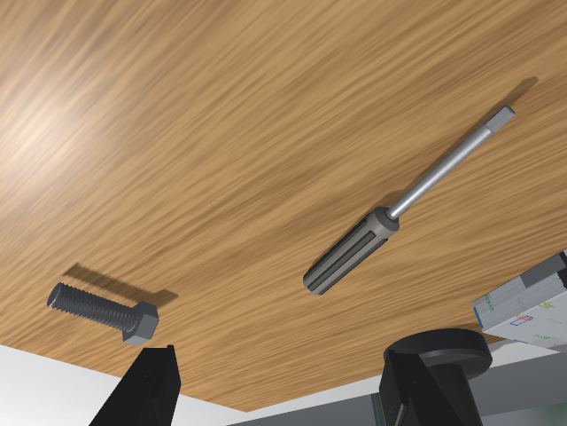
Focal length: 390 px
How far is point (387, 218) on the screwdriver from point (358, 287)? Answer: 0.088 m
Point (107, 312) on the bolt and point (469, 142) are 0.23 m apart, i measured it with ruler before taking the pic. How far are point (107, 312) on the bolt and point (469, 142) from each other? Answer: 0.23 m
